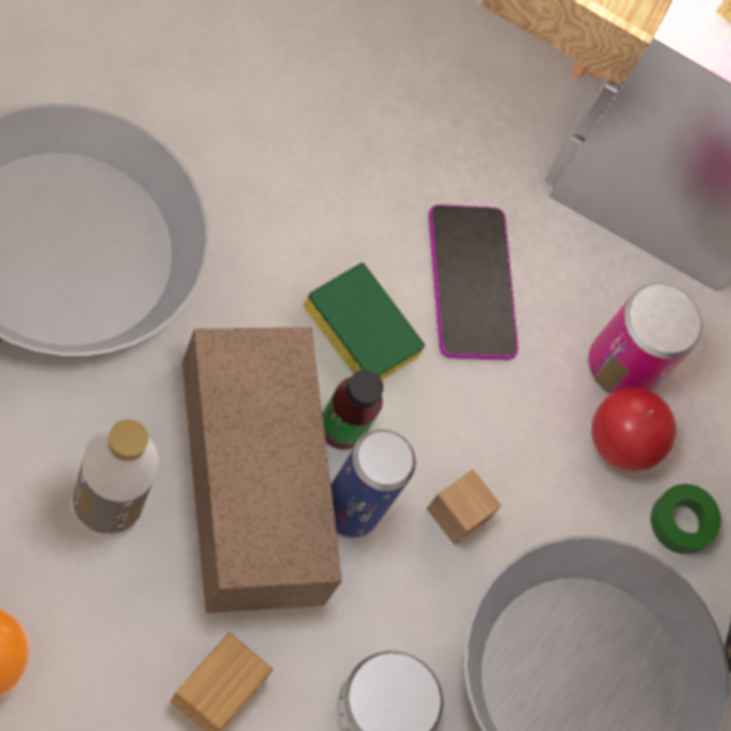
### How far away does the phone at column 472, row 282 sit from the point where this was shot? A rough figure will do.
It's 6 ft away.

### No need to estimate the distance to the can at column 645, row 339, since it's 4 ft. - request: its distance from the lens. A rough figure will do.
4 ft from the camera.

